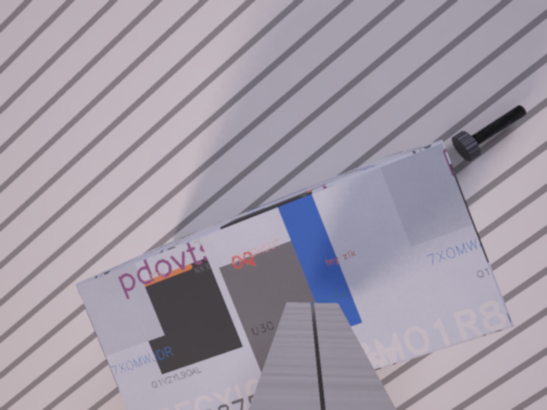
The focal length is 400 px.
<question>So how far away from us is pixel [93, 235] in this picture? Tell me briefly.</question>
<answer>Measured from the camera, pixel [93, 235] is 0.225 metres away.</answer>
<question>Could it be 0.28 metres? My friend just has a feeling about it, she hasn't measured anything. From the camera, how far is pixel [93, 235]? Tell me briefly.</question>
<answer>In camera coordinates, pixel [93, 235] has a depth of 0.225 metres.</answer>
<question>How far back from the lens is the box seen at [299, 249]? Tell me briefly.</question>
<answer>The z-distance from the camera to the box seen at [299, 249] is 0.123 metres.</answer>
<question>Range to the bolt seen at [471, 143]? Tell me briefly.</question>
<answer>The range from the camera to the bolt seen at [471, 143] is 0.183 metres.</answer>
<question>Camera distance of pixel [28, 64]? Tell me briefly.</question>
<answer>Pixel [28, 64] sits 0.222 metres from the camera.</answer>
